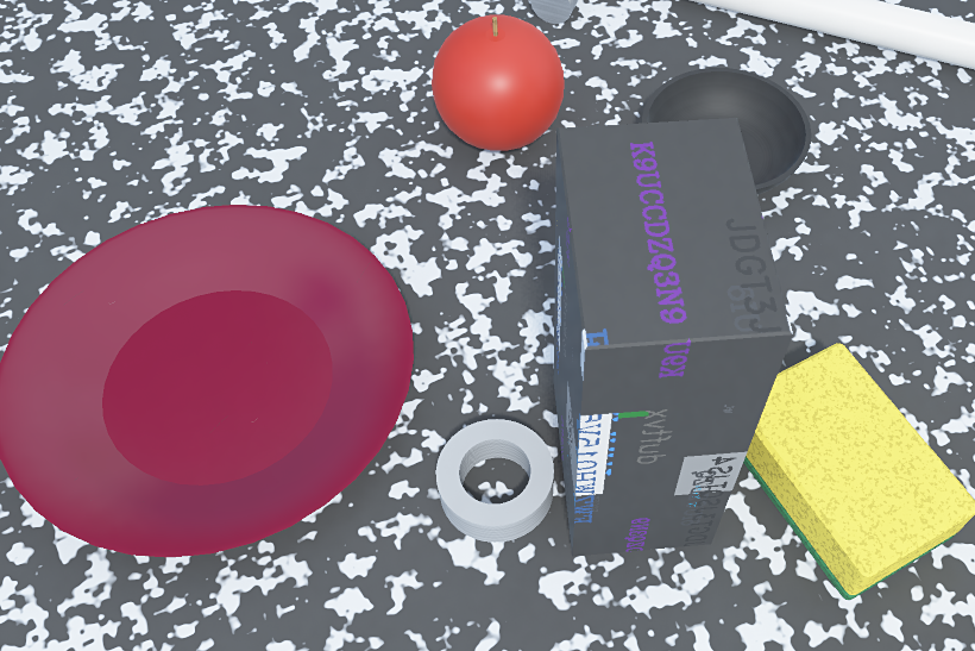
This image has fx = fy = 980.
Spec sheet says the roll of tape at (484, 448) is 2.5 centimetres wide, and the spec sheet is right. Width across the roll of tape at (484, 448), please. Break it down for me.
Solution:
Physical span = 2.5 cm (given)
So the width is 2.5 cm.
